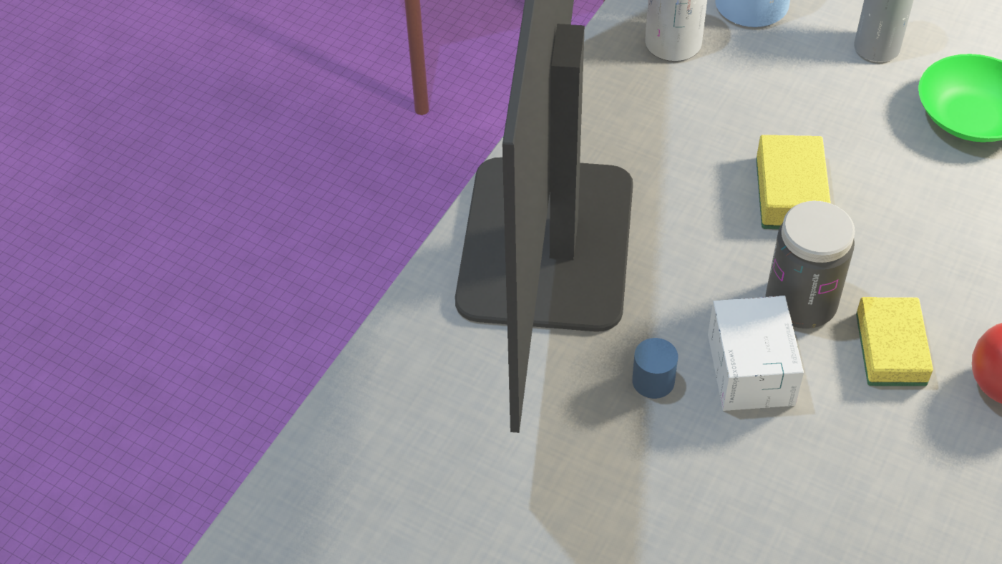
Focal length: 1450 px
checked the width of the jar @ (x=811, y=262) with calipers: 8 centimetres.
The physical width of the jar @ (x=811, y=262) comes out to 8 centimetres.
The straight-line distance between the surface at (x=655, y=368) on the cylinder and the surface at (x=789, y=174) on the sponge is 33 centimetres.
